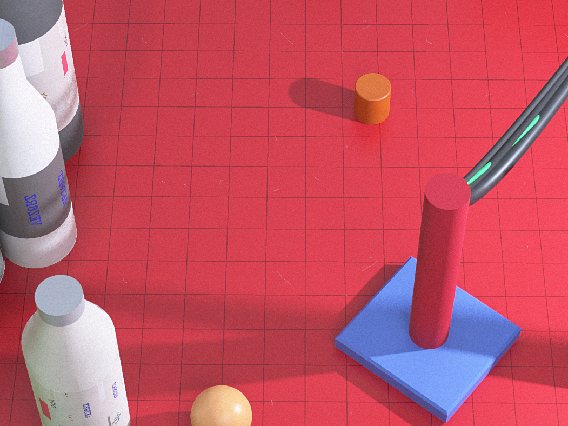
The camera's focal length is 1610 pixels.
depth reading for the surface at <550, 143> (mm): 1287
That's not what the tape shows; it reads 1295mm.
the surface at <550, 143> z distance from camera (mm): 1295
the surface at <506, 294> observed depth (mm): 1213
